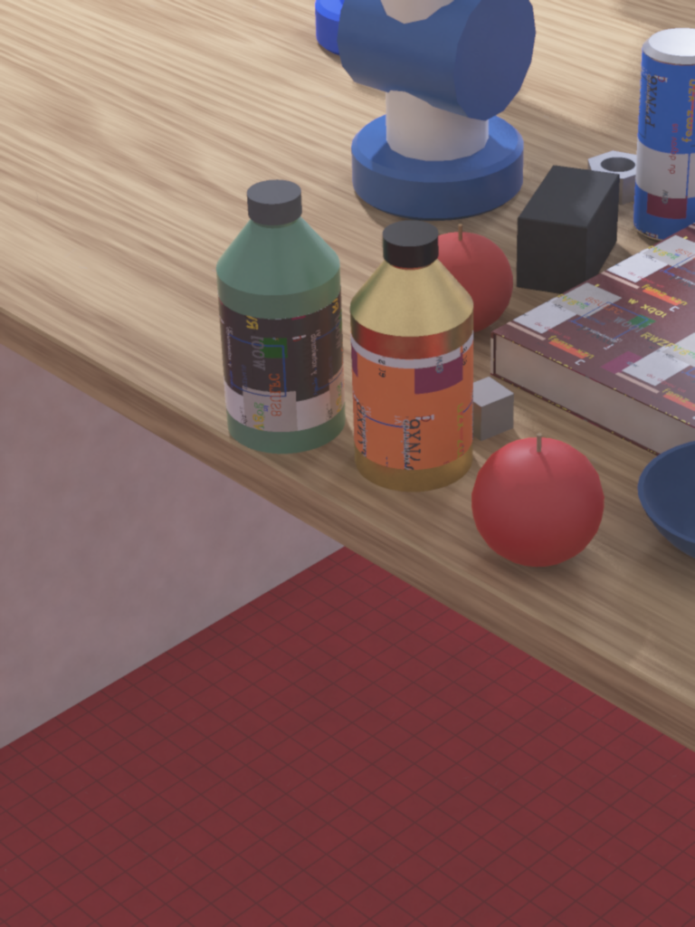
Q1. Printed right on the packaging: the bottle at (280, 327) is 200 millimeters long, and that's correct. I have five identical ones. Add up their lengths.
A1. That comes to 1000 millimeters.

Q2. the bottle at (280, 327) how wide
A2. 87 millimeters wide.

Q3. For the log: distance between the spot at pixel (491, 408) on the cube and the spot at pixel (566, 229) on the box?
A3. I get 224 millimeters.

